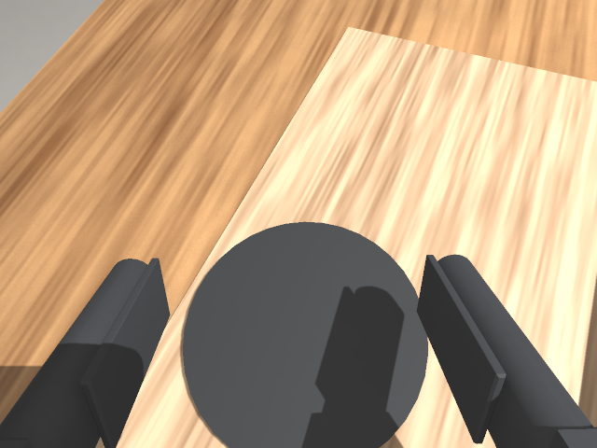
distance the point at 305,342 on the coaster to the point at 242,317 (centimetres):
2.5
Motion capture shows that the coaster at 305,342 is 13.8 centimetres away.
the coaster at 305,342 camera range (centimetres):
13.8
